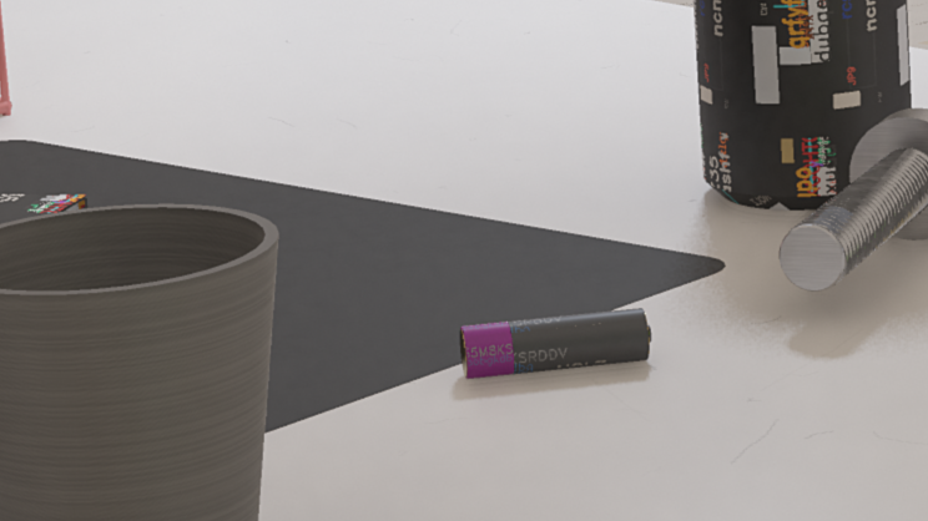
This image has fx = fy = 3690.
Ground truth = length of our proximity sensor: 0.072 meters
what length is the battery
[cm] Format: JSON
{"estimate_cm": 5.2}
